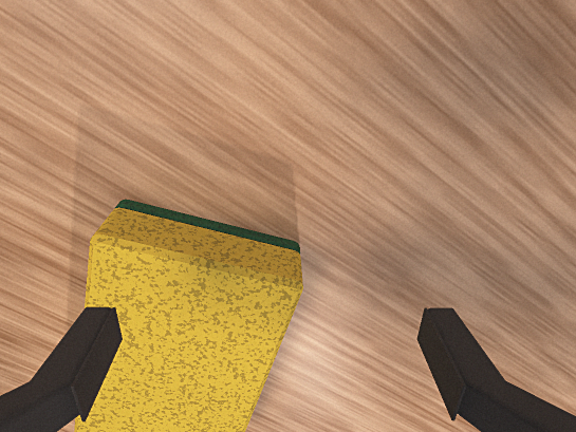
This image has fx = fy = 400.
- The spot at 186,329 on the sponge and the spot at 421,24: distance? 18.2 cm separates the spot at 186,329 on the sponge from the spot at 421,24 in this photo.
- It's 18.2 cm.
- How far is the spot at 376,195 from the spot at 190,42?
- I get 11.9 cm.
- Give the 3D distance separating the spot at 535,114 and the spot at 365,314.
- Straight line: 14.5 cm.
